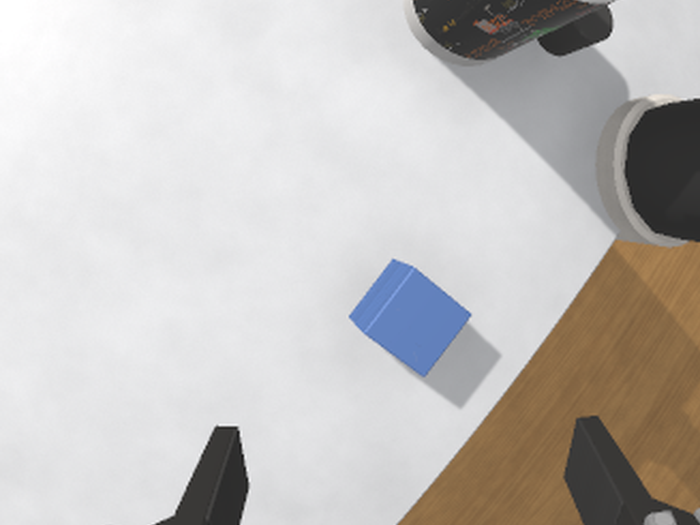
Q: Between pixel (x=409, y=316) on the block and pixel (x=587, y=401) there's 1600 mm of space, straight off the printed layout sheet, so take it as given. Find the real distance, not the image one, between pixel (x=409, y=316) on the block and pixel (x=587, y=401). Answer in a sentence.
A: Measured in 3D, the distance from pixel (x=409, y=316) on the block to pixel (x=587, y=401) is 1600 mm.
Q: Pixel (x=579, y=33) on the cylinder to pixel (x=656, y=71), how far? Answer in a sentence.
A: As the crow flies, pixel (x=579, y=33) on the cylinder to pixel (x=656, y=71) is 125 mm.
